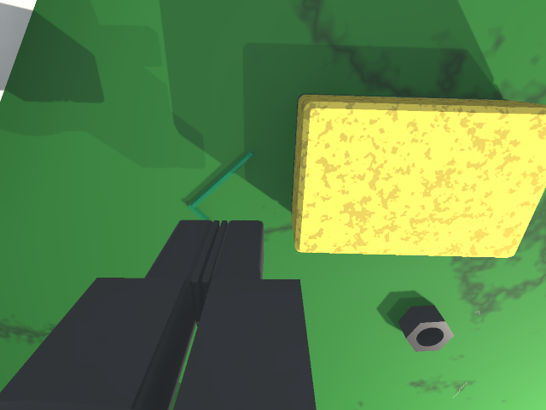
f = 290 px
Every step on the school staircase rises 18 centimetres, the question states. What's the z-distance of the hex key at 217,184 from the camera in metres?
0.149m
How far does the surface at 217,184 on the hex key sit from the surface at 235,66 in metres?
0.057m
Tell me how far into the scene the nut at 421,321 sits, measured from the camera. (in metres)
0.176m
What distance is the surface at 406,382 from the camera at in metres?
0.221m
